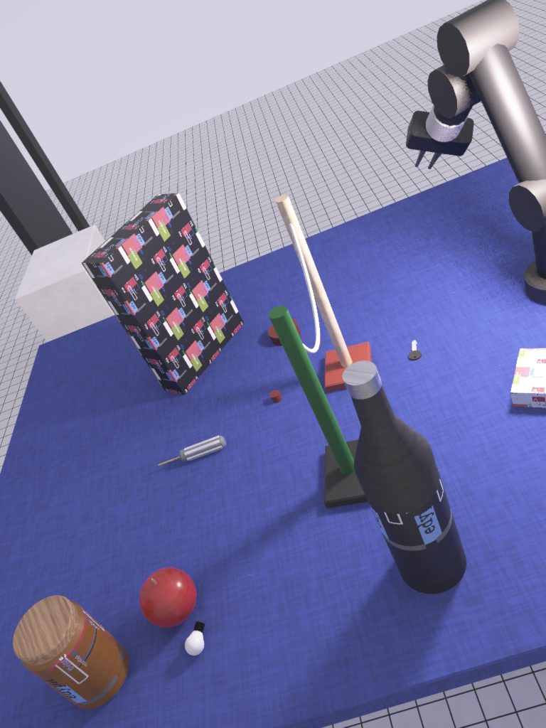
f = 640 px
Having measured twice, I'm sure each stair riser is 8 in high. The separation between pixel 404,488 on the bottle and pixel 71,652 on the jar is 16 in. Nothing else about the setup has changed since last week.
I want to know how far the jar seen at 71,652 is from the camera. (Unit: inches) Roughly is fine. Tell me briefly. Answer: 27 in from the camera.
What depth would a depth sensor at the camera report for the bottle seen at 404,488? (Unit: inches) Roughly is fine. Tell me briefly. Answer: Depth: 23 in.
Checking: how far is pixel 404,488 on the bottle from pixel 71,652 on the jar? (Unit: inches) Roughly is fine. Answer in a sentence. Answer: I get 16 in.
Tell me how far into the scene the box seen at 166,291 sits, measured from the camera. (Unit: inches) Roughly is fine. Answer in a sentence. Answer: That's 43 in.
